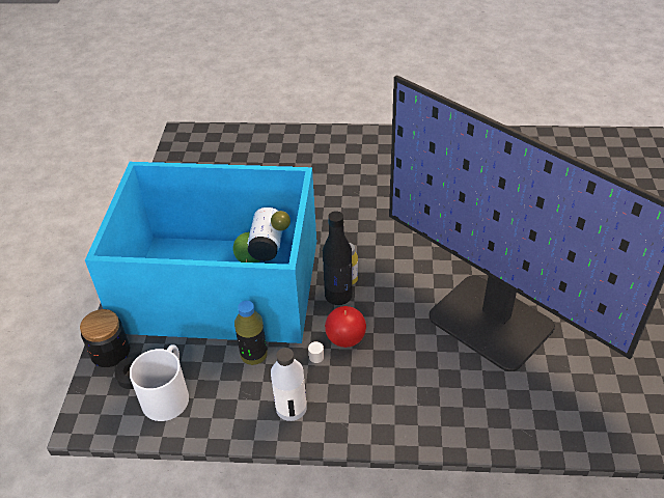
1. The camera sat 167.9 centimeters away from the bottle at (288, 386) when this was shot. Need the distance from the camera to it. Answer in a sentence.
No need to estimate: it's 167.9 centimeters.
